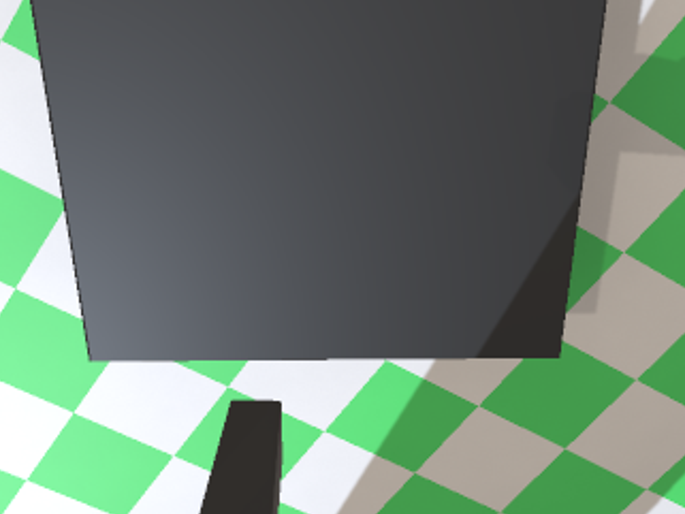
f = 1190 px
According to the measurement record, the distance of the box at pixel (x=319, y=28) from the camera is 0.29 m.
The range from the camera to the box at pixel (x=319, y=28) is 0.29 m.
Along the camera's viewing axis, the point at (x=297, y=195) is 0.318 m out.
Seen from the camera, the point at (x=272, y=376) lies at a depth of 0.397 m.
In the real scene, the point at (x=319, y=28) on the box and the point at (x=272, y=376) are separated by 0.144 m, point to point.
